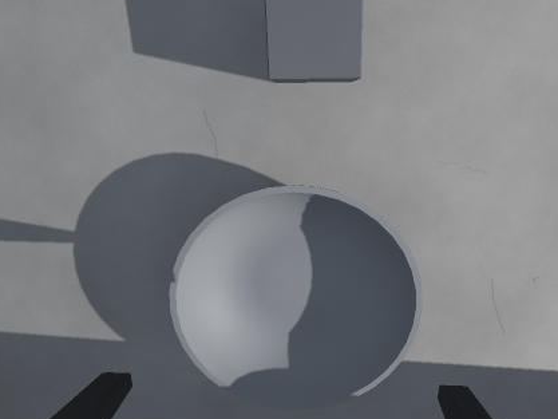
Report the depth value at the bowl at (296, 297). 20.8 centimetres
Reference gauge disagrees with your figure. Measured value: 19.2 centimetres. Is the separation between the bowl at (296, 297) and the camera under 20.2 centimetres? yes
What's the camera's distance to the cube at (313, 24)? 13.3 centimetres
